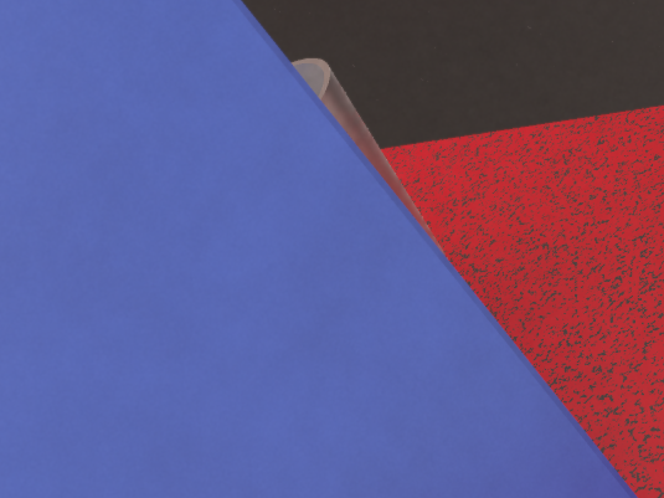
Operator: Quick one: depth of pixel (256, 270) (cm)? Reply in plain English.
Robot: The distance from the camera to pixel (256, 270) is 37.9cm.
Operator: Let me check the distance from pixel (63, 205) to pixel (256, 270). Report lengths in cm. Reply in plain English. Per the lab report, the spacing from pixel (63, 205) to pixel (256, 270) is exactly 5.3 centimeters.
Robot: Between pixel (63, 205) and pixel (256, 270), the distance is 5.3cm.
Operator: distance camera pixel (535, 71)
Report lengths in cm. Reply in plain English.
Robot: The depth of pixel (535, 71) is 117.9cm.
